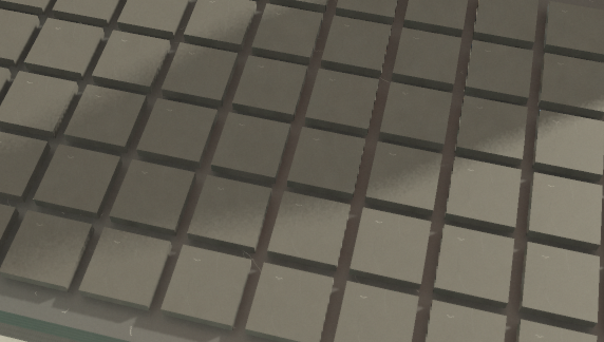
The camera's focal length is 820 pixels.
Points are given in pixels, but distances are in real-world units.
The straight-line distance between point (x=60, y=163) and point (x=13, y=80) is 1.3 inches.
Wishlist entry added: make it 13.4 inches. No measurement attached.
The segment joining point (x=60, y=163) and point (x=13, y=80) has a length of 1.3 inches.
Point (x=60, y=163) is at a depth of 7.8 inches.
